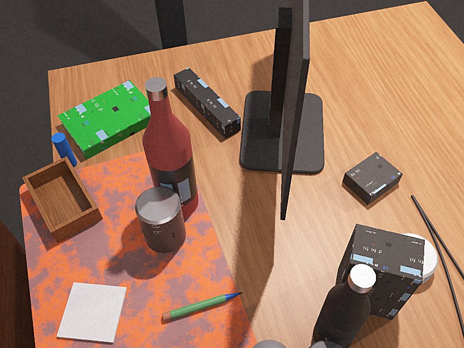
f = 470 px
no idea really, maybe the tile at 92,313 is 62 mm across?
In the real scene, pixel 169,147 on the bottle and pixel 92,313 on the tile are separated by 301 mm, point to point.
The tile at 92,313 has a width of 91 mm.
